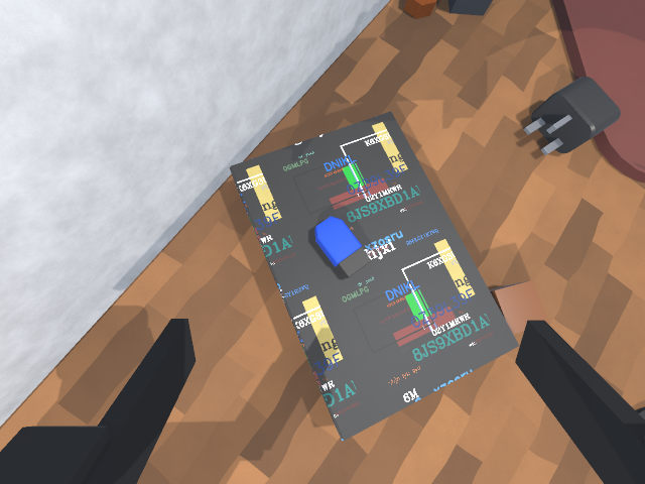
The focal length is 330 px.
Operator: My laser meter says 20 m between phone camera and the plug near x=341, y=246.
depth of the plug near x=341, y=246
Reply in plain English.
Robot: About 19.7 centimeters, going by the photo. Is 20 m a typo?
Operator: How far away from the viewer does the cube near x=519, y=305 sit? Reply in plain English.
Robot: Looks like 21.6 centimeters.
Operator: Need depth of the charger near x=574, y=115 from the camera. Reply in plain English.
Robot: Roughly 25.6 centimeters from the viewpoint.
